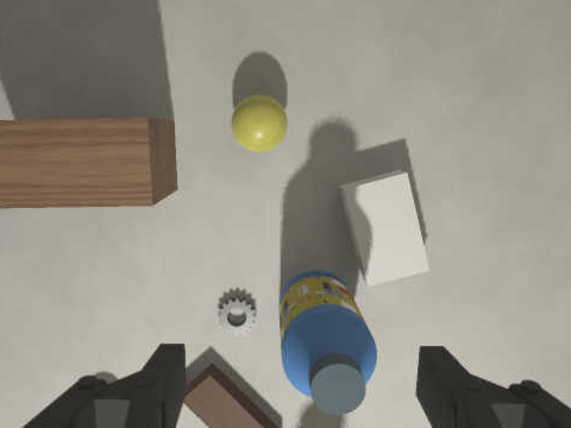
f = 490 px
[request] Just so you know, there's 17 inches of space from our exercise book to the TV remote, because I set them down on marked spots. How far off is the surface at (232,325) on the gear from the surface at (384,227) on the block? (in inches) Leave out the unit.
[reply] 5.5
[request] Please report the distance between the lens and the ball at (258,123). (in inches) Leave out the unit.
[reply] 12.7
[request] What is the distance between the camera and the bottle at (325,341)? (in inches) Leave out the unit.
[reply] 11.1
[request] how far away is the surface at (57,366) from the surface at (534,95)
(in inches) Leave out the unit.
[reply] 16.8
